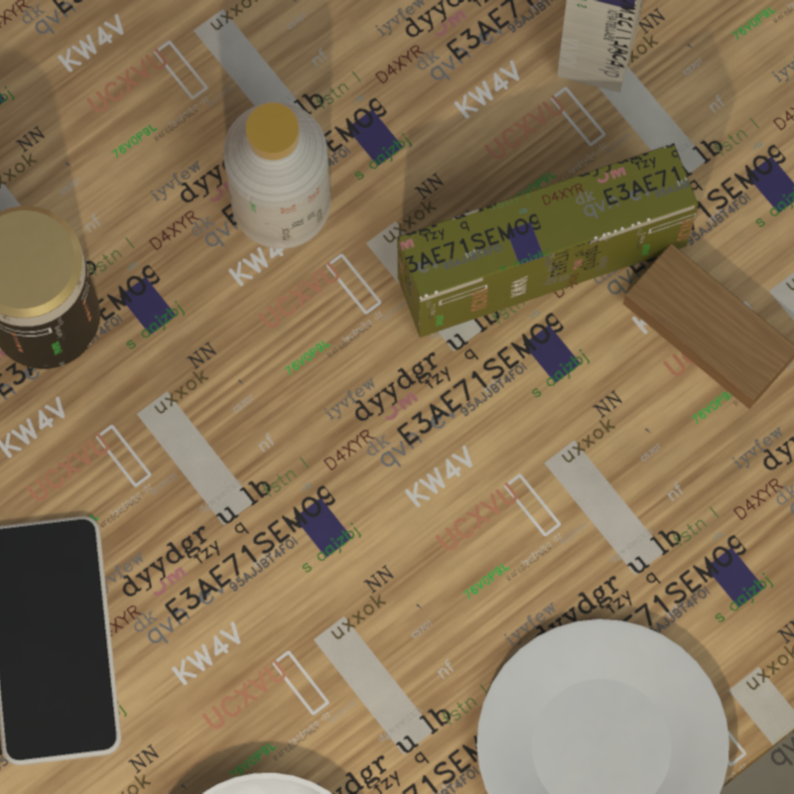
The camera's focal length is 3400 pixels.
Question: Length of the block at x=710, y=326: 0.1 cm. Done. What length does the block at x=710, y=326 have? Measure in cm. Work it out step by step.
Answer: 0.1 cm can't be right, so I'll go by the picture.
Depth ≈ 201.4 cm
Endpoints: (646, 272), (775, 379)
Size in the image = √((775 − 646)² + (379 − 272)²) = 168 px
Actual size = depth × size in the image / focal length = 201.4 × 168 / 3400 = 10.0 cm
